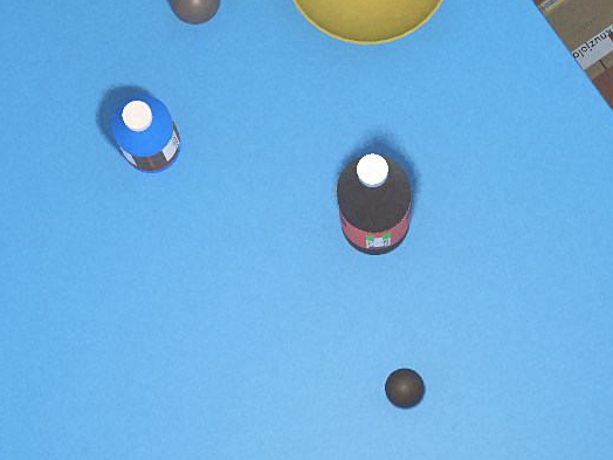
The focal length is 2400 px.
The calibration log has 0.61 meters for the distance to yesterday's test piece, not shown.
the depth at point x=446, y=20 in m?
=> Roughly 2.68 meters
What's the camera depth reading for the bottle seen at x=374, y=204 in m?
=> Roughly 2.42 meters
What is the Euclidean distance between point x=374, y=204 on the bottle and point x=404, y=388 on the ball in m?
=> Roughly 0.25 meters
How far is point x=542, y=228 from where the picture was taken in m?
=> Roughly 2.64 meters
